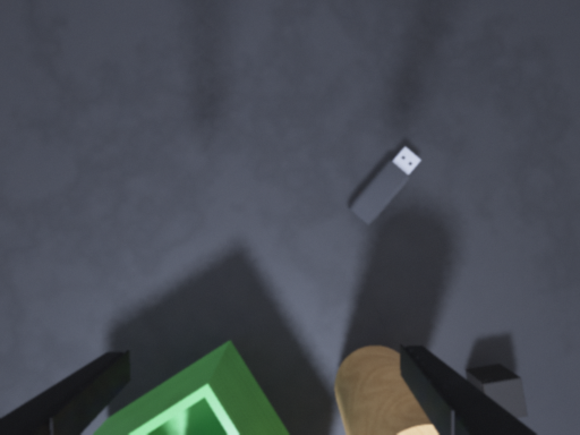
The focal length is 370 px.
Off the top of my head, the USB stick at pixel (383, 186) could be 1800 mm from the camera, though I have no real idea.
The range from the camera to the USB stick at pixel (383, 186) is 210 mm.
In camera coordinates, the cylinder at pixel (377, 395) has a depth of 160 mm.
